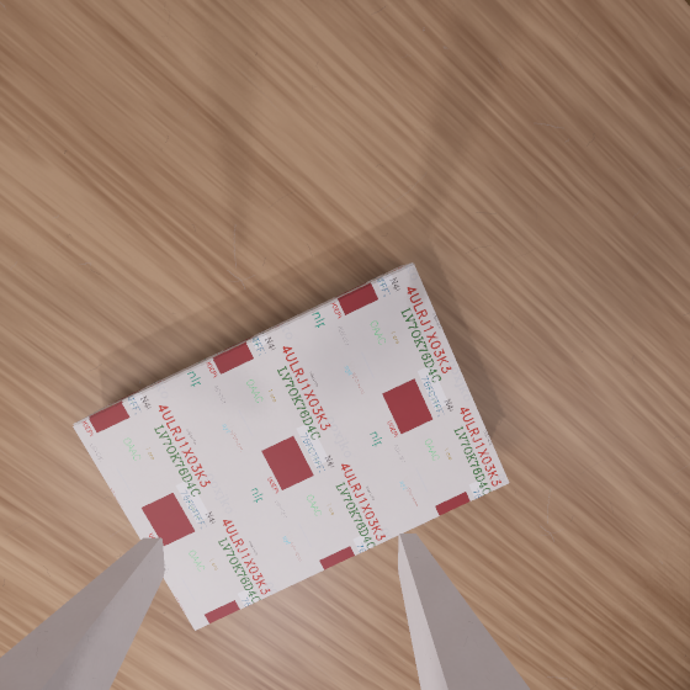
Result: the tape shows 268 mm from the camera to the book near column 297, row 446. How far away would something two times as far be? Going by the figure you gave, it's 536 mm.
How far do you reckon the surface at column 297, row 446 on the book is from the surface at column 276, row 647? Straight line: 180 mm.
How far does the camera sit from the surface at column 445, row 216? 291 mm.
